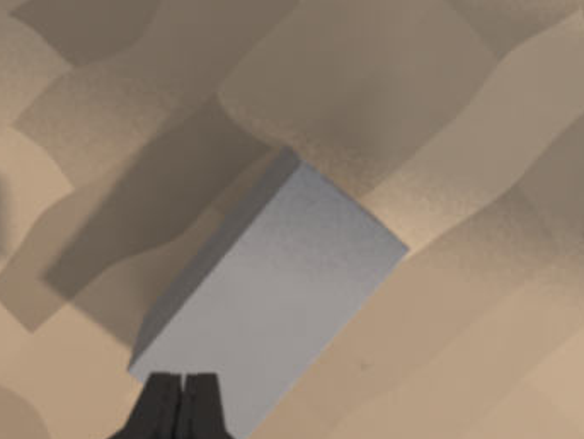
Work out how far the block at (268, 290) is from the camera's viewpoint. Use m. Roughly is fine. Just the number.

0.17

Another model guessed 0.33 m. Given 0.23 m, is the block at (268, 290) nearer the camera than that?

Yes.

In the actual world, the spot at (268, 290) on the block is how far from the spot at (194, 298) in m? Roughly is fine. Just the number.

0.02

